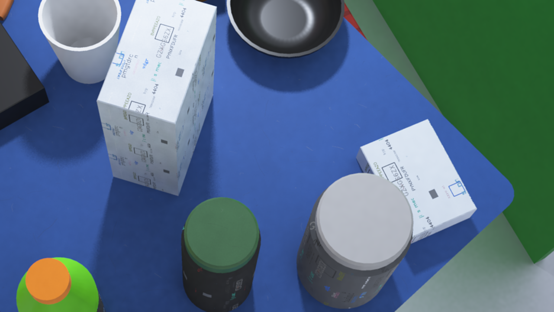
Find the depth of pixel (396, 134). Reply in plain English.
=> It's about 927 mm away.
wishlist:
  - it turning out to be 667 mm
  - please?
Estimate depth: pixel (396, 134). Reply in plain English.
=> Approximately 927 mm.
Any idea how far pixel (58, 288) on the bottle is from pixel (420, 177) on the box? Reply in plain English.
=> Roughly 351 mm in a straight line.
